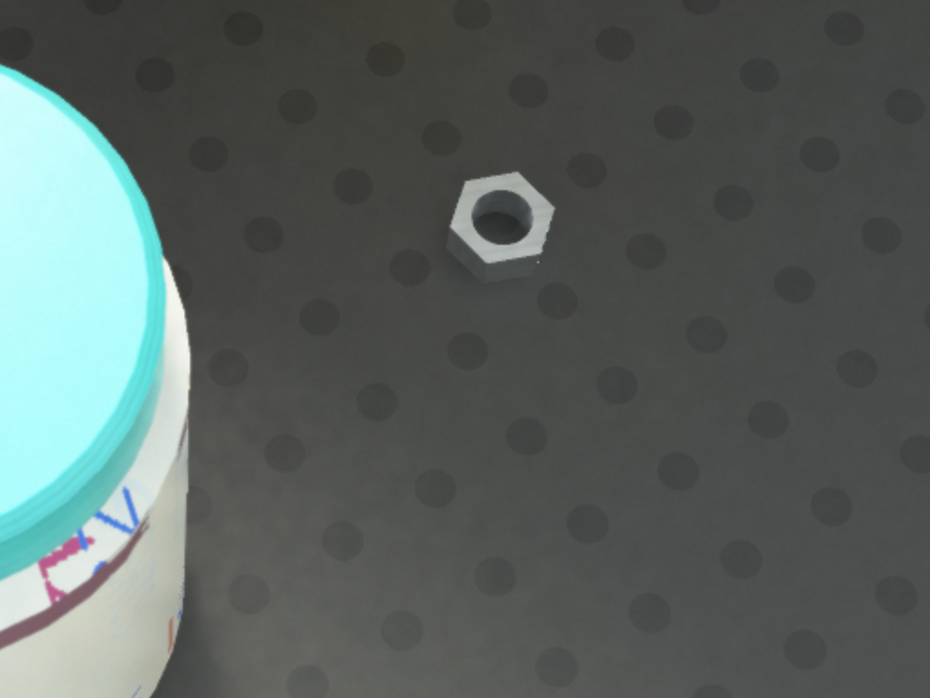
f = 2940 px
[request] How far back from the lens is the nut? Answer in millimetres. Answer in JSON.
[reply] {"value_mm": 410}
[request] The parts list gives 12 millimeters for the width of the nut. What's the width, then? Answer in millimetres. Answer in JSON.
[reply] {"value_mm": 12}
